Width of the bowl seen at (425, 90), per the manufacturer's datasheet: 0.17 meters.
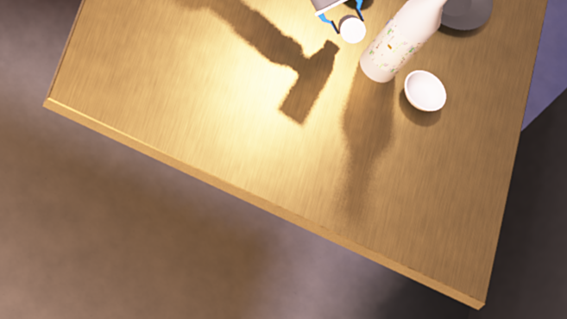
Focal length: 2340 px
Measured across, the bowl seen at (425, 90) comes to 0.17 meters.
